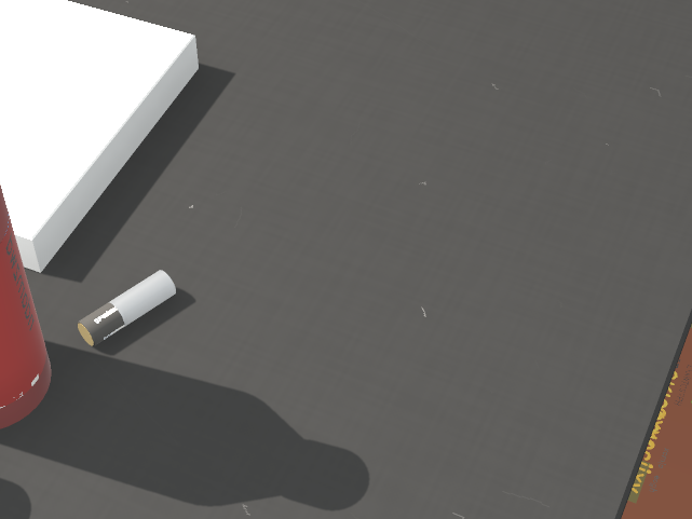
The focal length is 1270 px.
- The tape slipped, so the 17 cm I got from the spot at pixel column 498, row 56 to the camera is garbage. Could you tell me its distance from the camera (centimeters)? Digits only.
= 76.3
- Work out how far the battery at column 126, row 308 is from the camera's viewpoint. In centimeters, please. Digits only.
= 61.4
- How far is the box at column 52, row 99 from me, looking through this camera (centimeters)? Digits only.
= 69.6
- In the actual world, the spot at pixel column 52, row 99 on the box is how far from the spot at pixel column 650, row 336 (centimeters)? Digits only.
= 34.3
